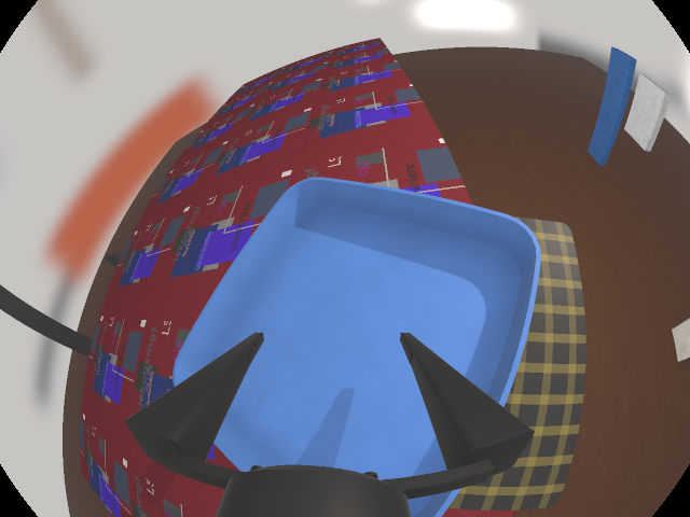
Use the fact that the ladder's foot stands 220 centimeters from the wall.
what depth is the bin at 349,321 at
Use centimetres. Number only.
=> 24.8
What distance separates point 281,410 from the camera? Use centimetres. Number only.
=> 21.6
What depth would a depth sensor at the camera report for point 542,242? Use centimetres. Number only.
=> 22.2
